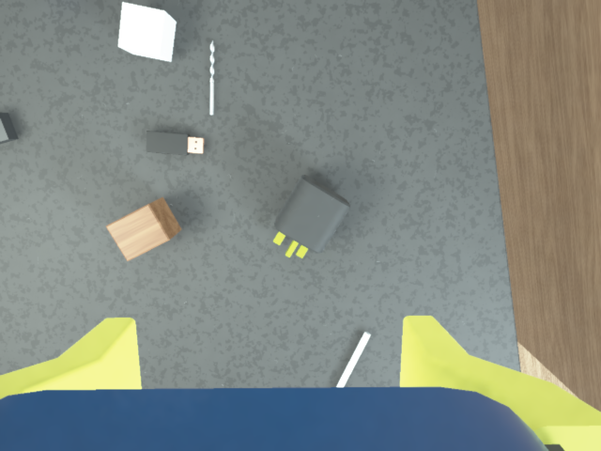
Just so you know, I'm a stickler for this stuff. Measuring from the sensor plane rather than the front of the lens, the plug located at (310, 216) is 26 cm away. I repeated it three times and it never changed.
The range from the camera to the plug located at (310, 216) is 26 cm.
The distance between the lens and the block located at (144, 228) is 26.2 cm.
